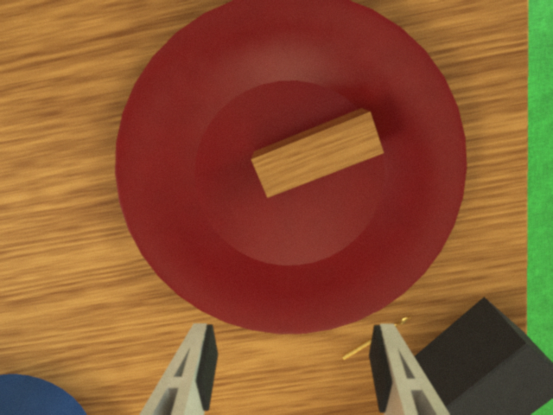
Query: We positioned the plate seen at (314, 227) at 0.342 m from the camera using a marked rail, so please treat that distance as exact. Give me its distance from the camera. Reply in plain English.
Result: Measured from the camera, the plate seen at (314, 227) is 0.342 m away.
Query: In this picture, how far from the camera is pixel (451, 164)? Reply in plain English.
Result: Seen from the camera, pixel (451, 164) lies at a depth of 0.307 m.
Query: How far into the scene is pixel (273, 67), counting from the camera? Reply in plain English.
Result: The scene depth at pixel (273, 67) is 0.299 m.
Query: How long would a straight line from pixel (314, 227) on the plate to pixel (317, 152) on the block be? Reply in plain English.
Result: The 3D distance between pixel (314, 227) on the plate and pixel (317, 152) on the block comes to 0.078 m.
